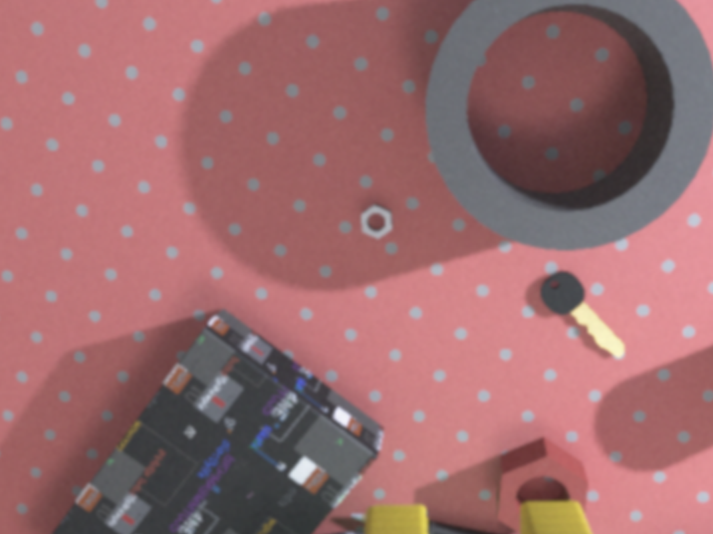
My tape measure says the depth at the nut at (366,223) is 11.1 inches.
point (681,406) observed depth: 11.4 inches.
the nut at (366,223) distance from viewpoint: 11.1 inches.
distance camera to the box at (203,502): 11.5 inches.
